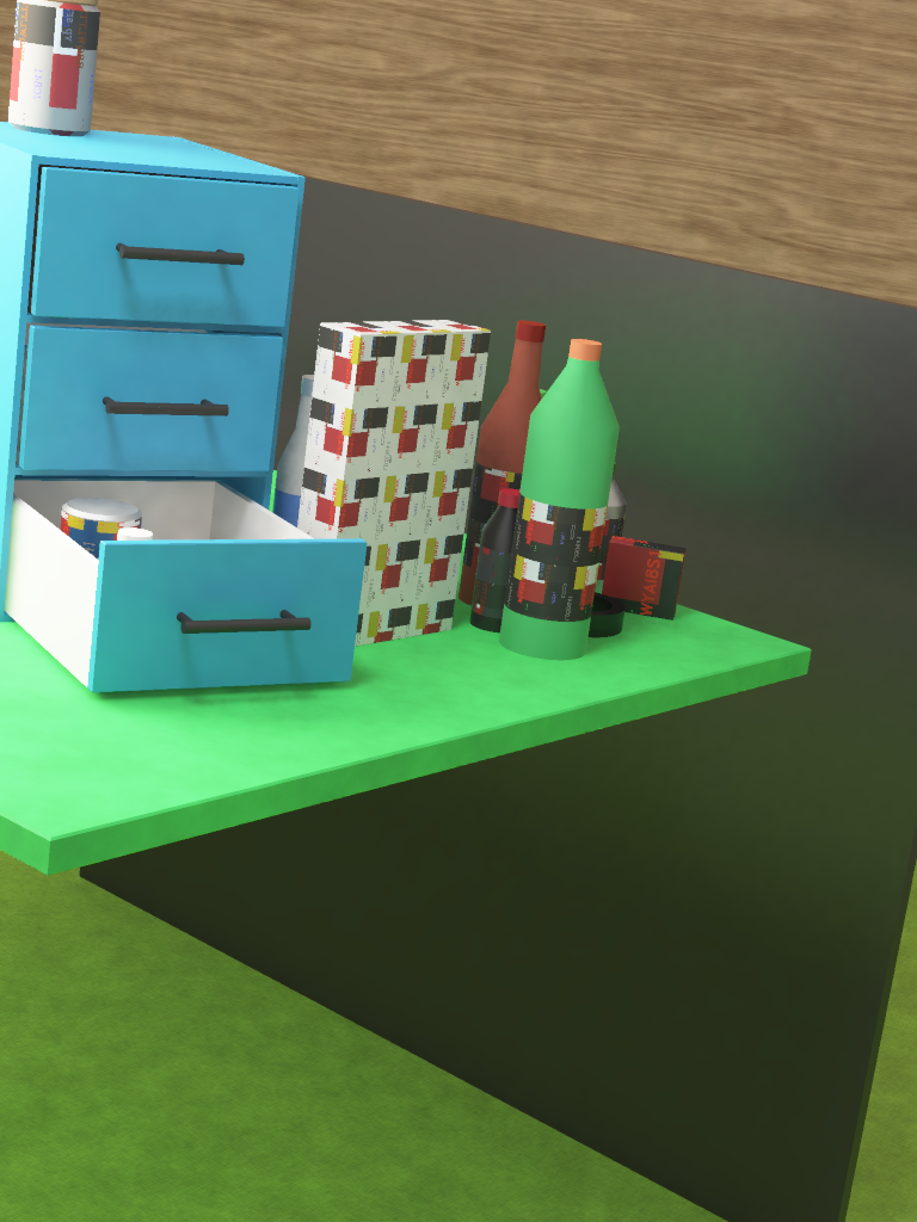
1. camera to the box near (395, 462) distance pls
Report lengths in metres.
In camera coordinates, the box near (395, 462) has a depth of 2.14 meters.
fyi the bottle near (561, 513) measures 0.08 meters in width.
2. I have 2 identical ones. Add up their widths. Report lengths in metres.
It works out to 0.16 meters.
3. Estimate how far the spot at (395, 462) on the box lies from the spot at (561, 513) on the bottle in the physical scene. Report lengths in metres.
Measured in 3D, the distance from the spot at (561, 513) on the bottle to the spot at (395, 462) on the box is 0.16 meters.
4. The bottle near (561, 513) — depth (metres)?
The distance between the lens and the bottle near (561, 513) is 2.01 meters.
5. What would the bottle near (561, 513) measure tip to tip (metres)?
The overall length of the bottle near (561, 513) works out to 0.29 meters.
